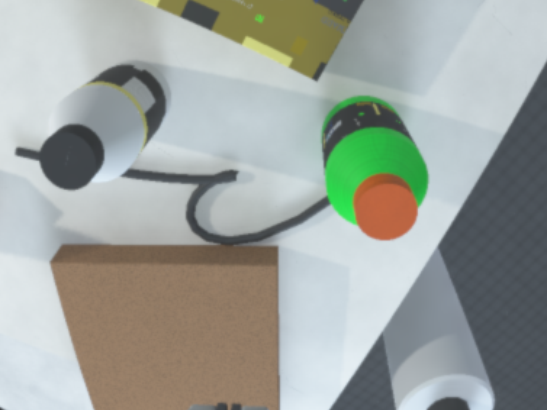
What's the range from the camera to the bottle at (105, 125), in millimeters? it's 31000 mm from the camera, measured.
It looks closer to 260 mm, so I'd double-check that 31000 mm.
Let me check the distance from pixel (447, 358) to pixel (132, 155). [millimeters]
317 mm
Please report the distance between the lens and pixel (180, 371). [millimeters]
417 mm
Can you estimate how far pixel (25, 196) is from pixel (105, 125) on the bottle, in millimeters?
166 mm
